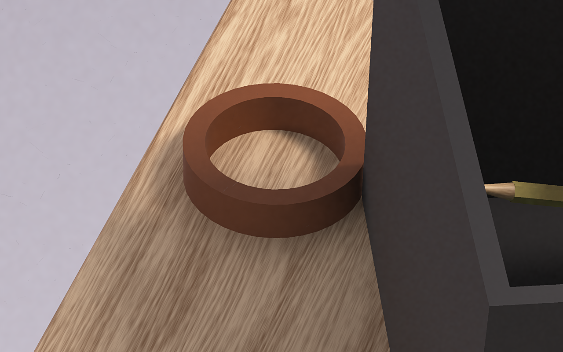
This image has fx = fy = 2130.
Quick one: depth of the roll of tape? Roughly 1114 millimeters.
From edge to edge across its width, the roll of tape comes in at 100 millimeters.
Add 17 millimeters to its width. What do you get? 117 millimeters.
